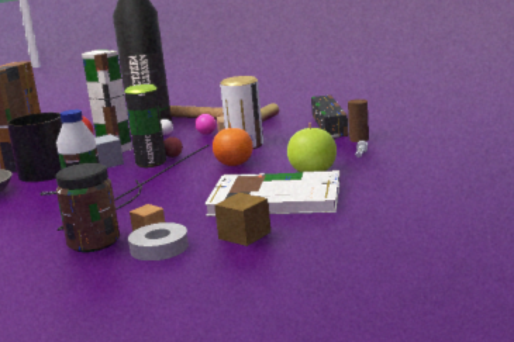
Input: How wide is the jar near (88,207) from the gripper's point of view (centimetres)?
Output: about 6.3 centimetres
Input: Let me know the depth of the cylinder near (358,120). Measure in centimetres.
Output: about 123.5 centimetres
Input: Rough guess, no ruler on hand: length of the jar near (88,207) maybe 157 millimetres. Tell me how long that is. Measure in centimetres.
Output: about 10.7 centimetres
